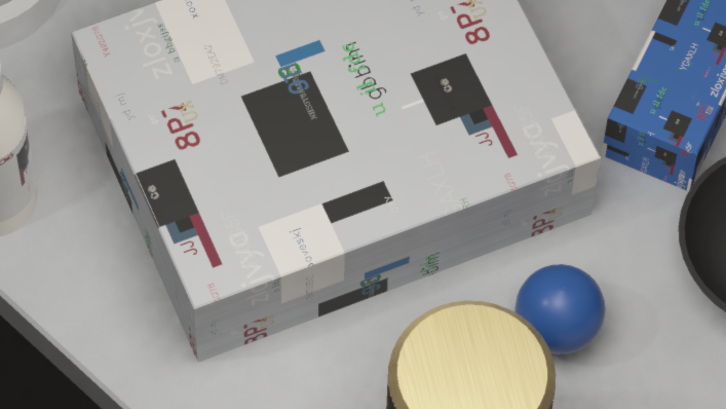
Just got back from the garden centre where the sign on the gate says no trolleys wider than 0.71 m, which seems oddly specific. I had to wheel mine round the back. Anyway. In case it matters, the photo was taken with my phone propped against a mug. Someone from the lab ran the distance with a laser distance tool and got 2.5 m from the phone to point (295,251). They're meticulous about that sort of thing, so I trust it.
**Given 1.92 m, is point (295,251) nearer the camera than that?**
no

